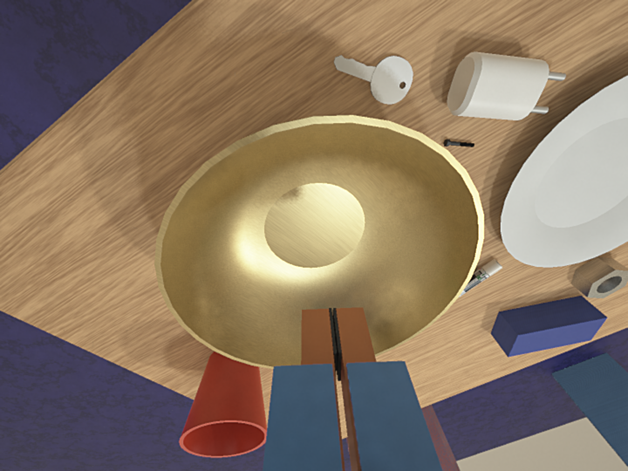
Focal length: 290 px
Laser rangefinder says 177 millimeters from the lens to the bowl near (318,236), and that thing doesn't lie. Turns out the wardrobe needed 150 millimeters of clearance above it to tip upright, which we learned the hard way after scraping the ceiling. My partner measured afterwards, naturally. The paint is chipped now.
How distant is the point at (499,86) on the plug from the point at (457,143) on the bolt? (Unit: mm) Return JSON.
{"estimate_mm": 33}
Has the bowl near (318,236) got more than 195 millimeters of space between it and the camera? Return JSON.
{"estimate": false}
